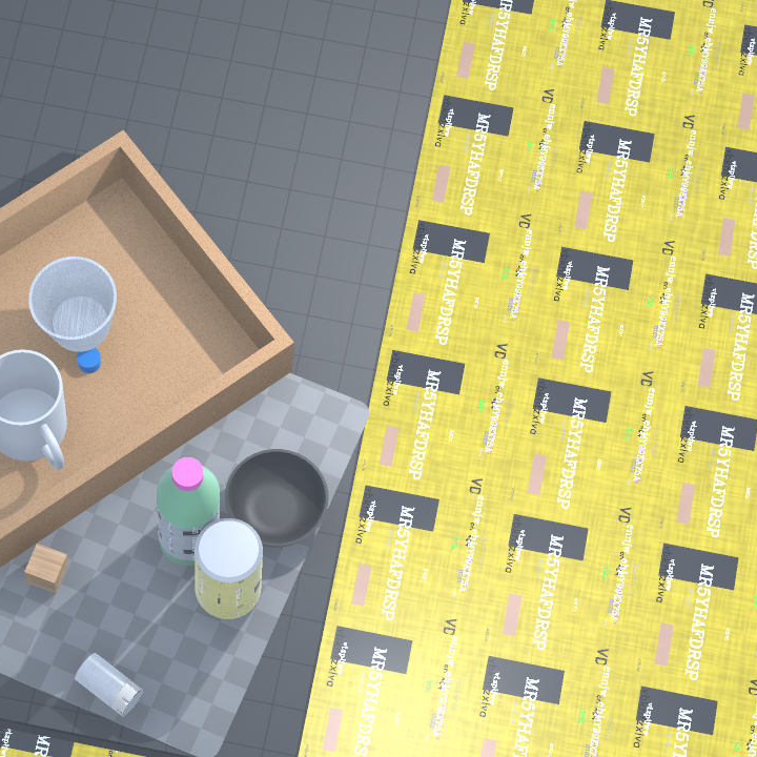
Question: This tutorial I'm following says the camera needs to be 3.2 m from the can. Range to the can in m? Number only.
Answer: 2.78

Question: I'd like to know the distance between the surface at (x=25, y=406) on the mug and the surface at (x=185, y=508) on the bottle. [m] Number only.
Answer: 0.27

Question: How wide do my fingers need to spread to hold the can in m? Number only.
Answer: 0.06

